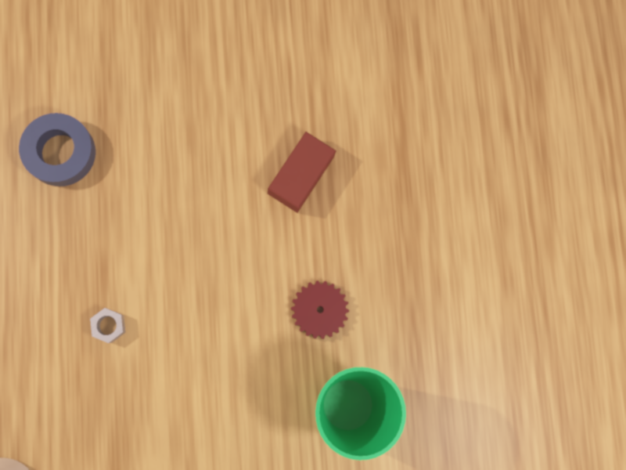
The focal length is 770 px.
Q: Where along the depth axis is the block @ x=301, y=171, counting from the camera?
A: around 667 mm
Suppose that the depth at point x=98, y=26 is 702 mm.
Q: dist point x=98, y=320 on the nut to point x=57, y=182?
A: around 124 mm
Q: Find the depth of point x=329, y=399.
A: around 660 mm
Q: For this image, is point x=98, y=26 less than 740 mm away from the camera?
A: yes
